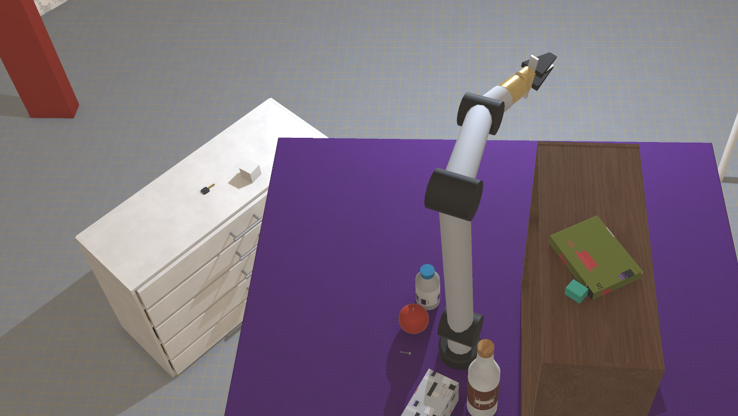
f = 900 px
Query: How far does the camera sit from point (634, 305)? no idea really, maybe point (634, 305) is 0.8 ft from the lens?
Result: The depth is 4.5 ft.
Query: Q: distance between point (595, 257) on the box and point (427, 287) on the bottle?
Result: Roughly 1.7 ft.
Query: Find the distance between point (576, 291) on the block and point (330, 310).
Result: Around 2.3 ft, point to point.
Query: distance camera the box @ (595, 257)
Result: Close to 4.7 ft.
